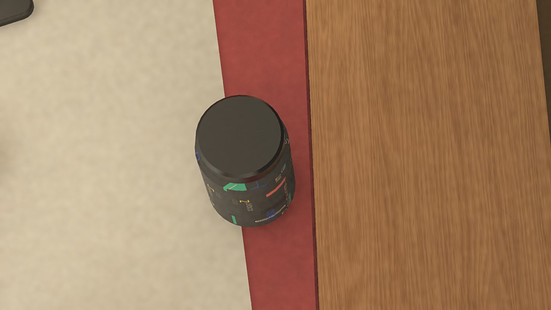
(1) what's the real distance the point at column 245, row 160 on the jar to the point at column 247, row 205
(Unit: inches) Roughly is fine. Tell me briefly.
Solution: 2 inches or so.
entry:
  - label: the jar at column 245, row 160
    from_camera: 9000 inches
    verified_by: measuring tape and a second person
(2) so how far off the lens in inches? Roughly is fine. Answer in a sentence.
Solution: Roughly 38 inches. The 9000 inches figure must have the wrong number or unit.
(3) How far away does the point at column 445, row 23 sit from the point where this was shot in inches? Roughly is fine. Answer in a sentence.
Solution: Its depth is about 73 inches.
